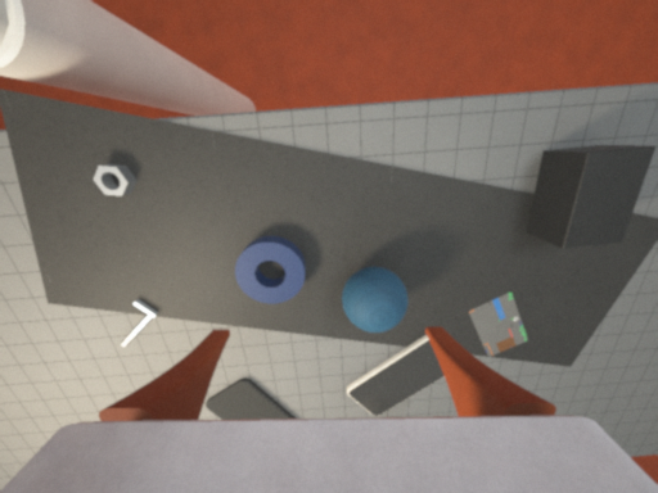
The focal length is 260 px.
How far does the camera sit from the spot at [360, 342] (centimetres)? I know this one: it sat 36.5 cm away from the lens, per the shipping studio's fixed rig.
36.5

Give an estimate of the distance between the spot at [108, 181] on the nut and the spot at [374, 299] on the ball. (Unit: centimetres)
29.2

